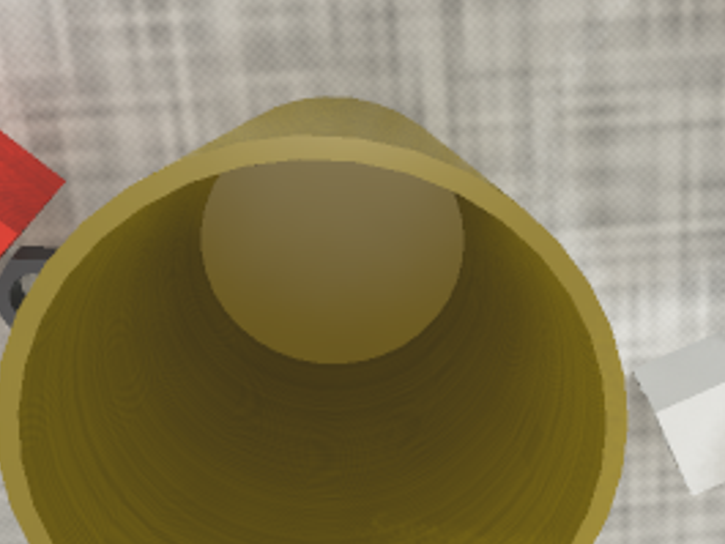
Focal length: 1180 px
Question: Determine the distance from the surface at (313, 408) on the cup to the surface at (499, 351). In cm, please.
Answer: 4 cm

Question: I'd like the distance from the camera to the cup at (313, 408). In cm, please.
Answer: 23 cm

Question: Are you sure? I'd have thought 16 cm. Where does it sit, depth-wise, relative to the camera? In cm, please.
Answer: 23 cm

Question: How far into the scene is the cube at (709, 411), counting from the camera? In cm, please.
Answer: 23 cm

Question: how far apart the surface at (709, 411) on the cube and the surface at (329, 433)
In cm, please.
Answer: 8 cm

